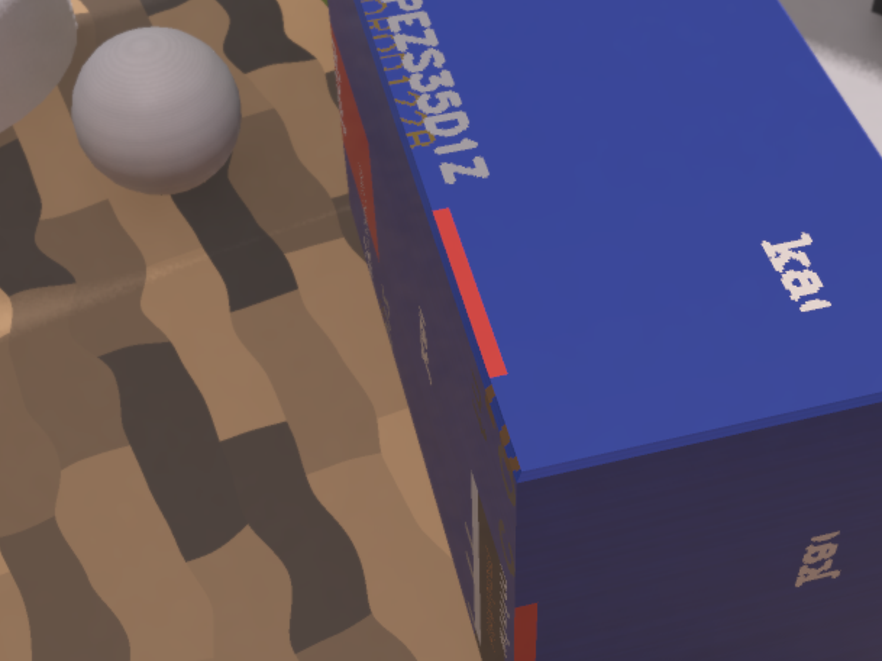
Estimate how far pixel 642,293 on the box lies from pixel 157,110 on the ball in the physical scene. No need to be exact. around 13 cm
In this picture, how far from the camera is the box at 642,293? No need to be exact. around 17 cm
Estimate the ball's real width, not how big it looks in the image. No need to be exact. around 3 cm
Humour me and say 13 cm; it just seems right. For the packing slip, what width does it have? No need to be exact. around 3 cm
